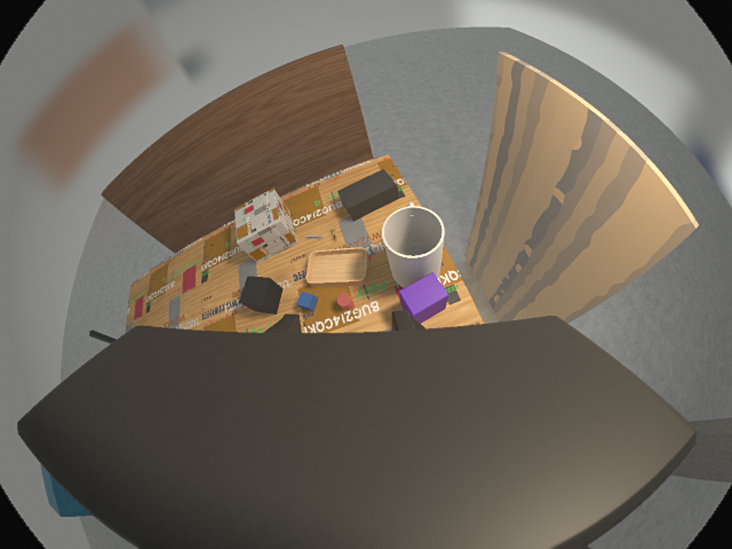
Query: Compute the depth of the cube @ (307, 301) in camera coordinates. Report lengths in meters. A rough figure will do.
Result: 0.43m
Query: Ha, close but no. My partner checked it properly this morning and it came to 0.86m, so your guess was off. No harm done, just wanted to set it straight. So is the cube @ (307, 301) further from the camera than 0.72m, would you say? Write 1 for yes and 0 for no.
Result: 1
